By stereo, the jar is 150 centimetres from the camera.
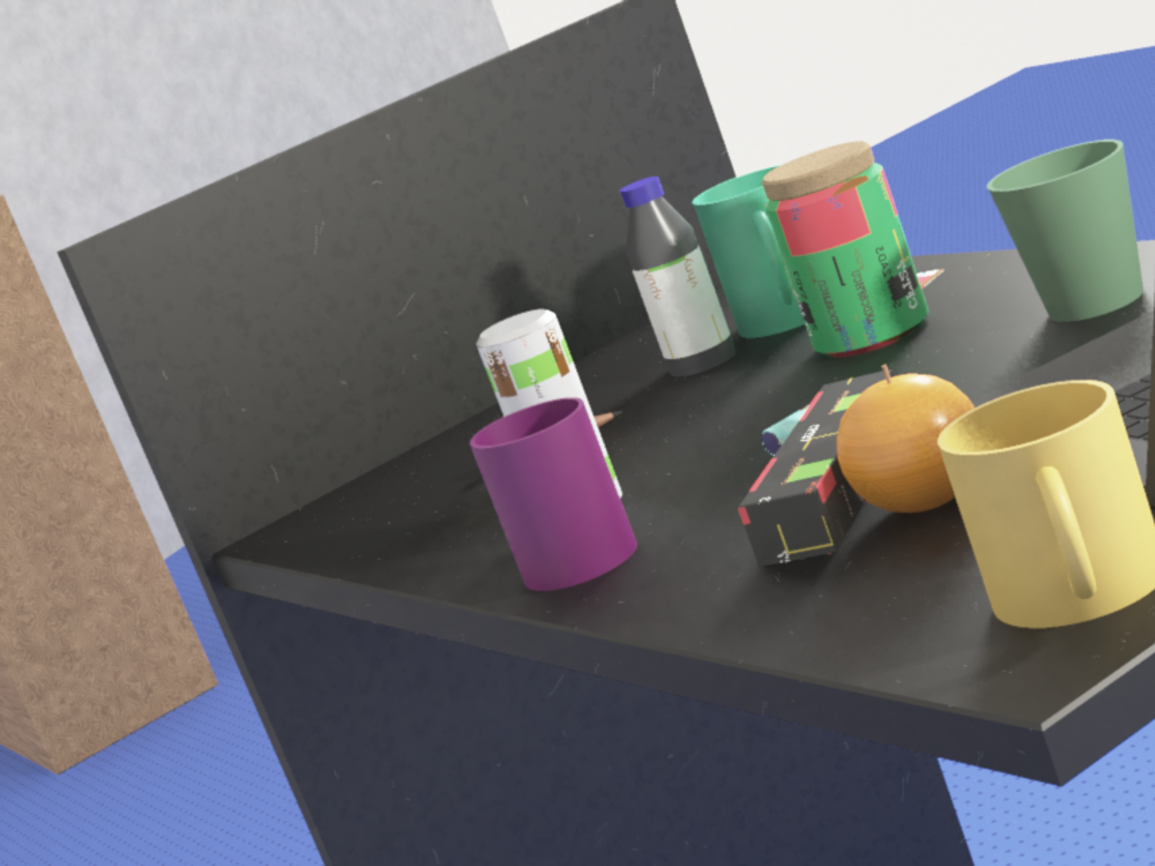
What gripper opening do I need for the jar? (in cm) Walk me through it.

Depth = 150.0 cm, as given
Edge pixels: (787, 269), (901, 231)
Apparent size = sqrt((901 - 787)^2 + (269 - 231)^2) = 120 px
Focal length: about 2110 px
True size = depth * apparent size / focal length = 150.0 * 120 / 2110 = 8.5 cm
